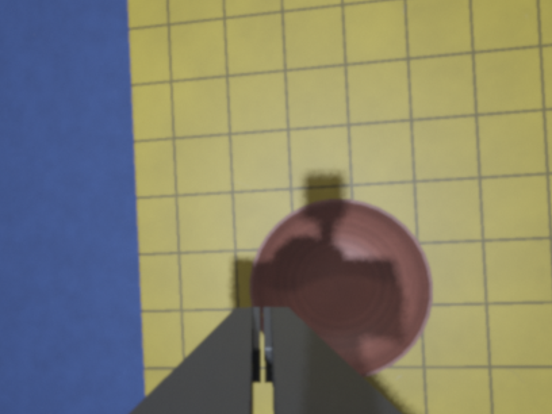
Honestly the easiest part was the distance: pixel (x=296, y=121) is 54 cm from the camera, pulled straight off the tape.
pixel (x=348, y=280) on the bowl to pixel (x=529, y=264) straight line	18 cm.
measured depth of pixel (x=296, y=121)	54 cm.
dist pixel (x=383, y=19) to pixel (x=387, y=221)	22 cm.
